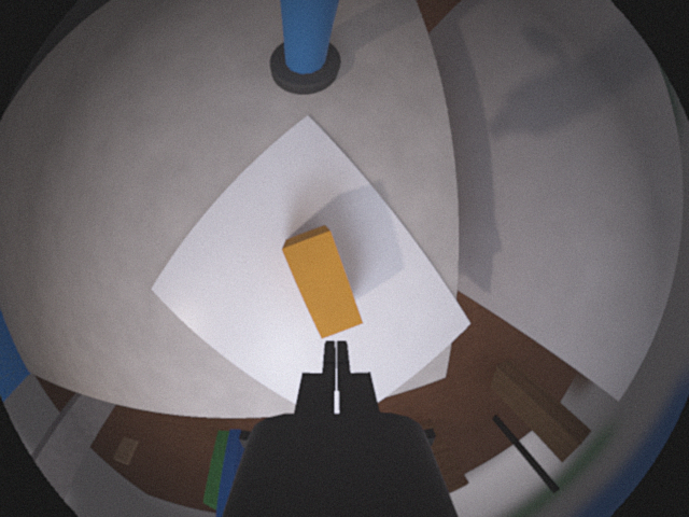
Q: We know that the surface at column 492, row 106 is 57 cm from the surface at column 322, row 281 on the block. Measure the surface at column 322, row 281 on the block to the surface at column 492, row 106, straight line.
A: 57 cm
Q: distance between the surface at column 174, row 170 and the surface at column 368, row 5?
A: ~34.5 cm
